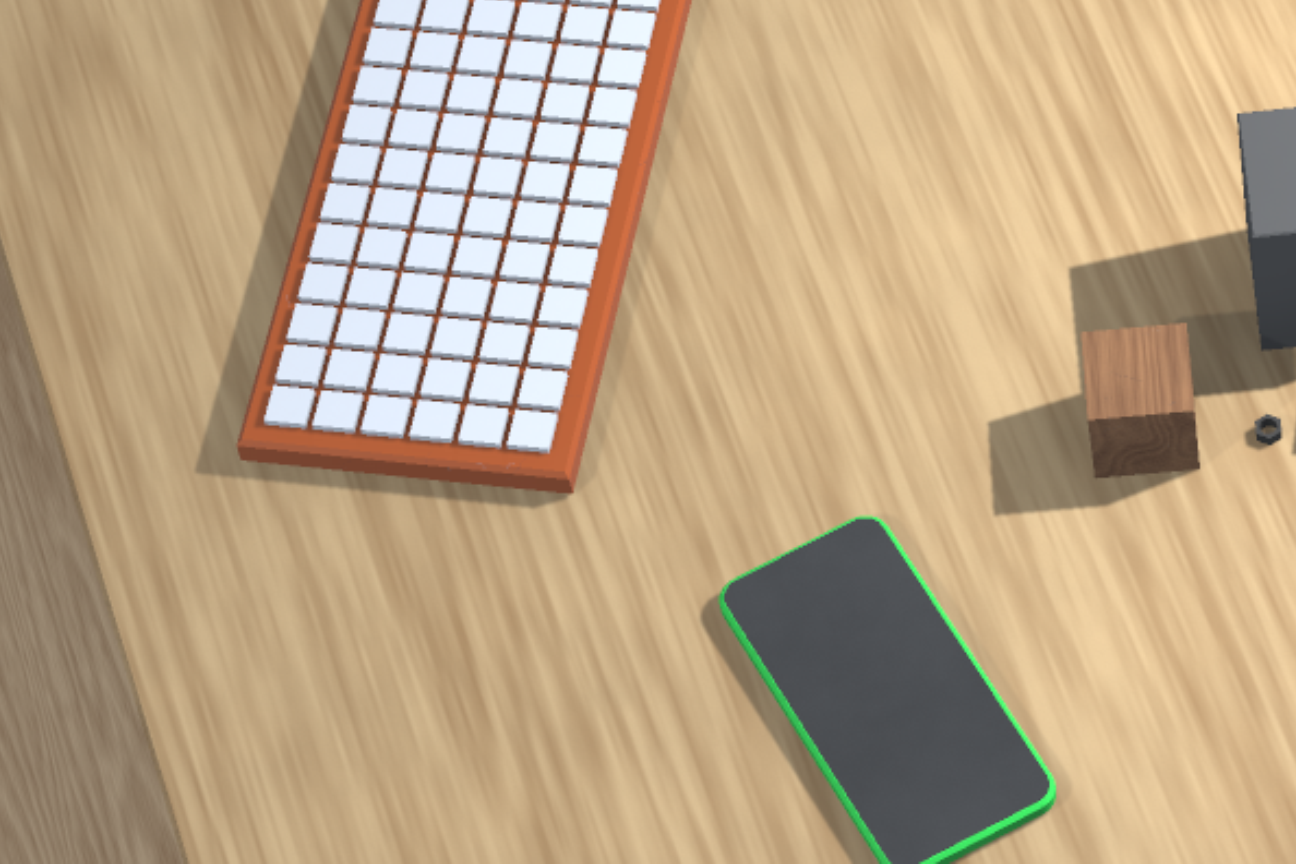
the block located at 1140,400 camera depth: 2.47 m.
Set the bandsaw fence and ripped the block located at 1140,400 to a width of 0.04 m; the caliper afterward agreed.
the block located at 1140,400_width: 0.04 m.
